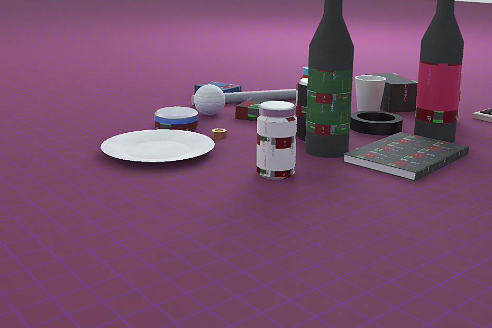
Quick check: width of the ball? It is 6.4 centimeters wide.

6.4 centimeters.

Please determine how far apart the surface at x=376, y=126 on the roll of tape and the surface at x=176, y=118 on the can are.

Roughly 38.2 centimeters.

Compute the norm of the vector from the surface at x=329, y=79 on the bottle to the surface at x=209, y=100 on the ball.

Roughly 34.5 centimeters.

